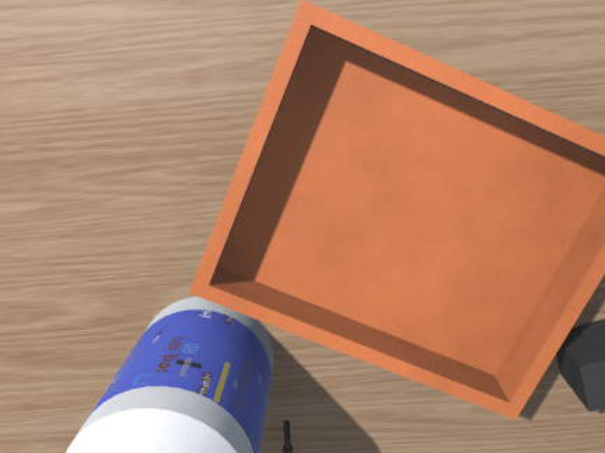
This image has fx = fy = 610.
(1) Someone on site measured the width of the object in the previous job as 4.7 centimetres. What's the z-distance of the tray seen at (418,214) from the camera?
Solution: 25.2 centimetres.
